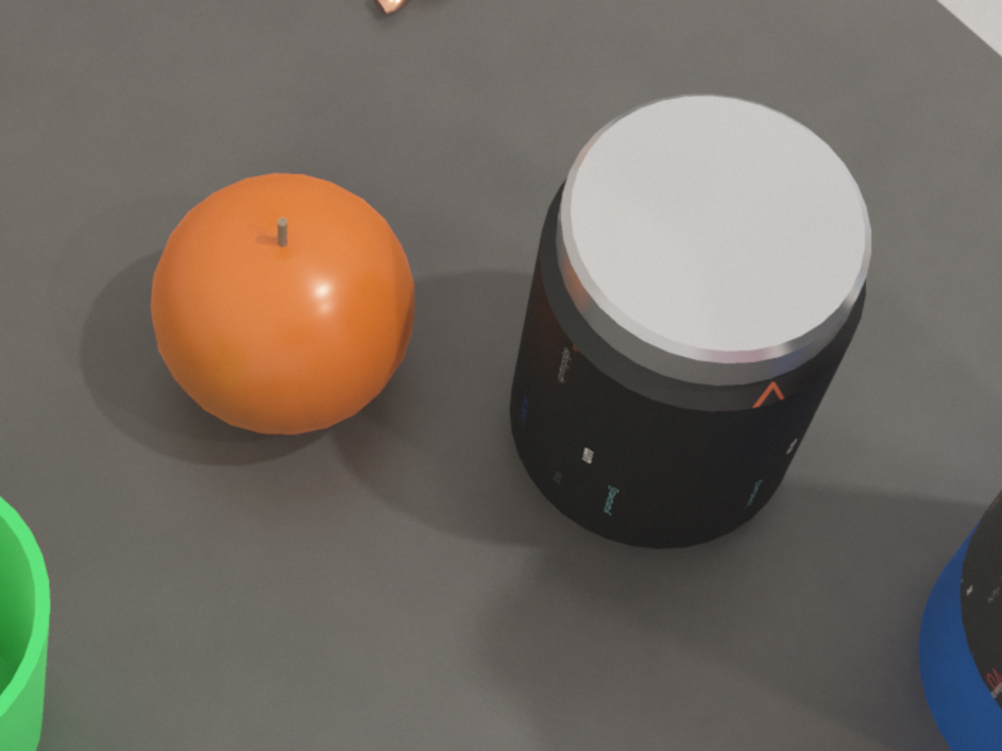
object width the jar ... 7.6 centimetres
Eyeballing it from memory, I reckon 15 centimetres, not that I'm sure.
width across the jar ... 7.6 centimetres
